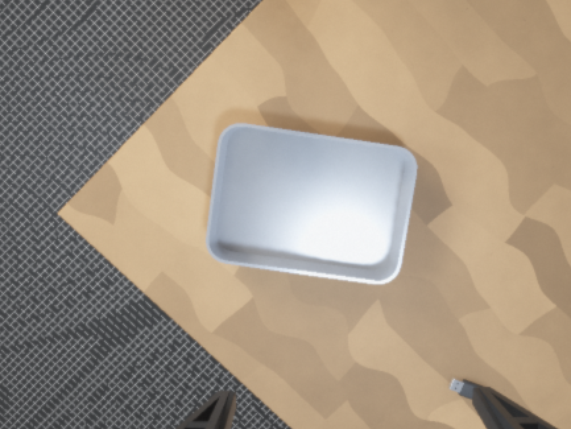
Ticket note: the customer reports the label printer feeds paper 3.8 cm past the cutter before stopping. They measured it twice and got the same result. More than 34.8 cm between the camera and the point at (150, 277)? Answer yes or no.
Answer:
Yes.
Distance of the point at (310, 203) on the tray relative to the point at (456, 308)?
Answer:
18.8 cm or so.
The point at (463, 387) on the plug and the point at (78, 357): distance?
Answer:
The distance is about 128.4 cm.
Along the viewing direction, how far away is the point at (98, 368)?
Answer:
I'd estimate 137.7 cm.
